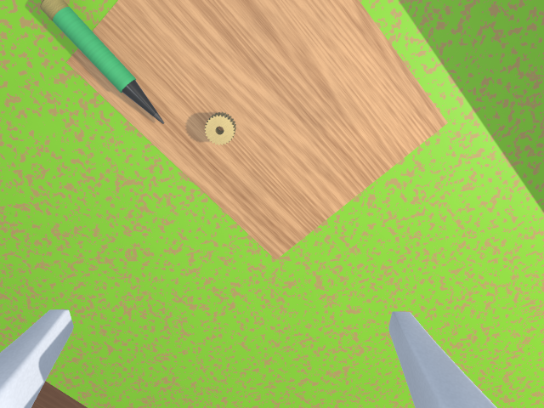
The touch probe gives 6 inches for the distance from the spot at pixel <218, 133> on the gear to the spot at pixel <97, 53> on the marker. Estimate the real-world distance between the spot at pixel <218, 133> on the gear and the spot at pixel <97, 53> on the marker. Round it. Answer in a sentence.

The stated value is 6 inches.

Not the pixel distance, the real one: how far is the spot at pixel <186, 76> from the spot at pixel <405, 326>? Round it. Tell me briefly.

Straight line: 15 inches.

